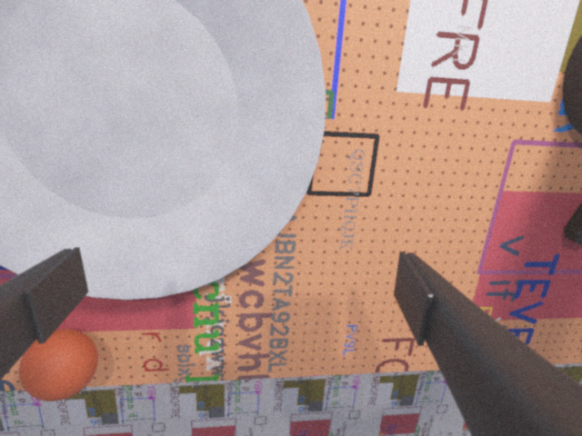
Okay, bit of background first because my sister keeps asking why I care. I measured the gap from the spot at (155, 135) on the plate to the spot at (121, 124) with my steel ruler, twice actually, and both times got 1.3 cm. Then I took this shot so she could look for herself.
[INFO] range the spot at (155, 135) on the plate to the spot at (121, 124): 1.3 cm.
